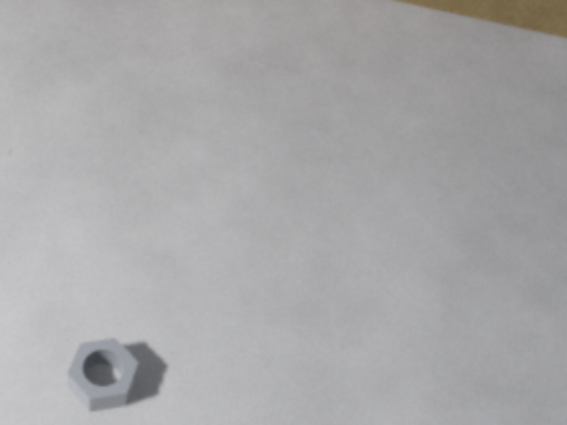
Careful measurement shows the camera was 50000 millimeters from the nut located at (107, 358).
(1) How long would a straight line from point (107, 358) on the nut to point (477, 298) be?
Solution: About 185 millimeters
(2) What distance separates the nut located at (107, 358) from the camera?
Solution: It looks closer to 276 millimeters, so I'd double-check that 50000 millimeters.
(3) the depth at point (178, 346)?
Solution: About 295 millimeters
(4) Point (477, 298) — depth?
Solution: About 353 millimeters
